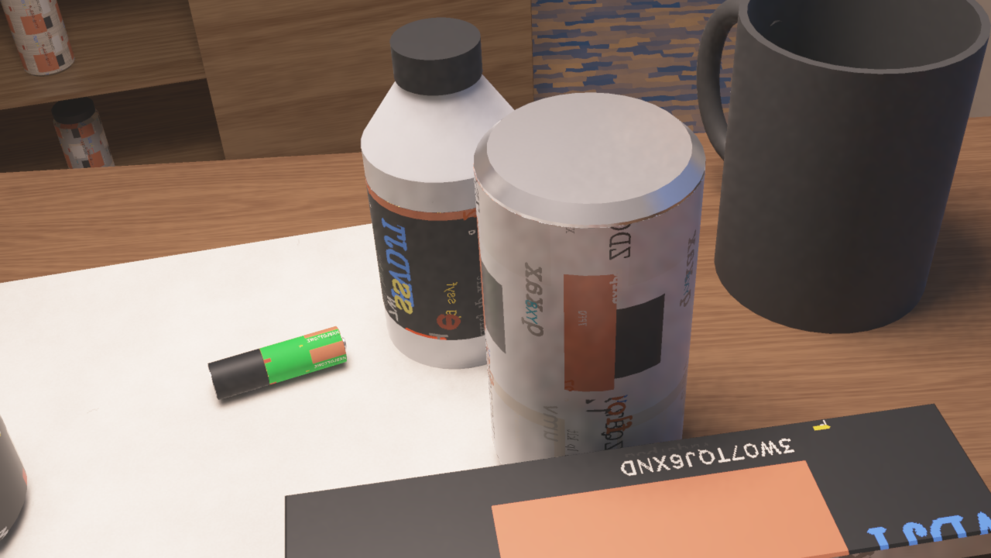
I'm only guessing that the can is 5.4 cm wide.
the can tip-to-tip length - 10.9 cm
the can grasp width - 6.3 cm
